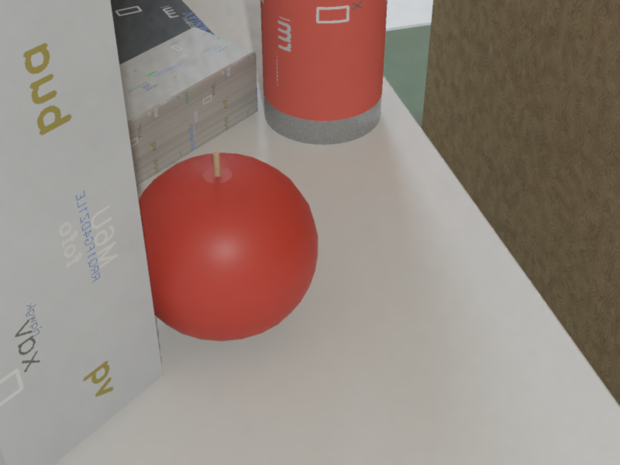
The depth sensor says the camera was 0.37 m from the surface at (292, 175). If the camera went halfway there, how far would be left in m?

0.185 m.

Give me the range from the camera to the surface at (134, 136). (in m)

0.351 m.

